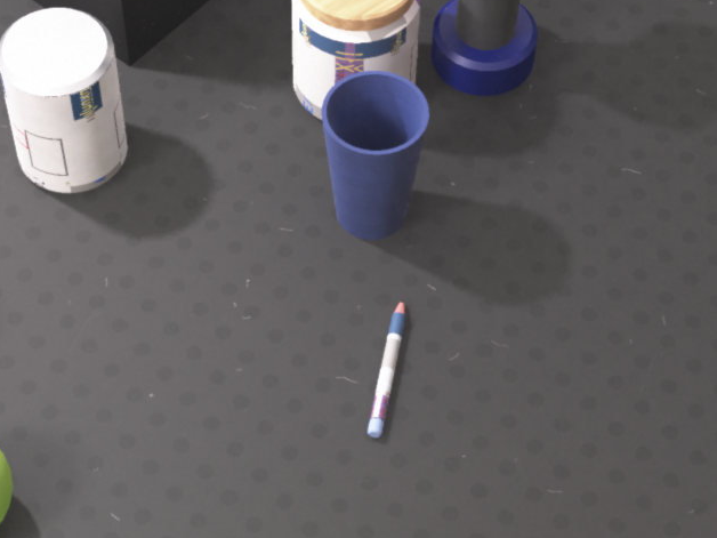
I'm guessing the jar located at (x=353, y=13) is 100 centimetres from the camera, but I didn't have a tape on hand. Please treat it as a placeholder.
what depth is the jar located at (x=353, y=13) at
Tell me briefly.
About 120.1 centimetres from the camera.

